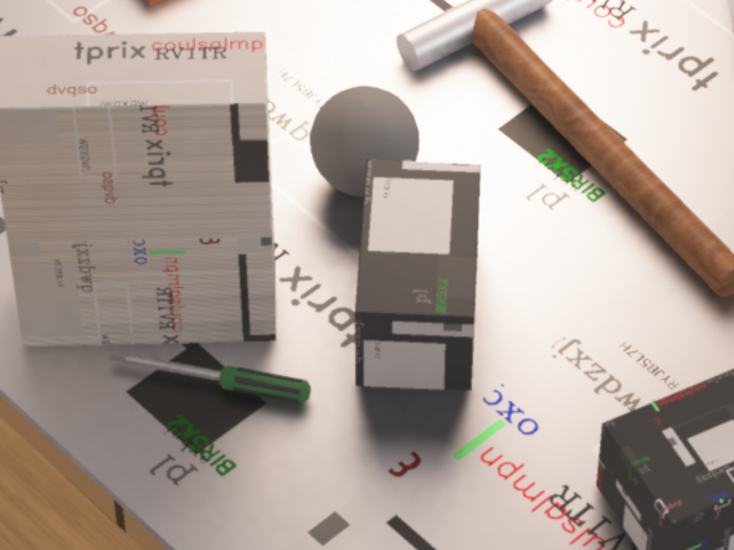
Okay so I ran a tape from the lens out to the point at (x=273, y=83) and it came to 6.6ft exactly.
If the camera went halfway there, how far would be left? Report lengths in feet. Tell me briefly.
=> It works out to 3.3ft.
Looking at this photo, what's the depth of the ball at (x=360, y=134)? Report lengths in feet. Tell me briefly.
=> The camera is 6.2ft from the ball at (x=360, y=134).
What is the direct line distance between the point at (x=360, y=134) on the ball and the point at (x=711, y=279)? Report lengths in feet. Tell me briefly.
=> Straight line: 0.8ft.
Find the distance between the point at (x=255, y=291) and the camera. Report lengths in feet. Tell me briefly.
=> The depth is 6ft.
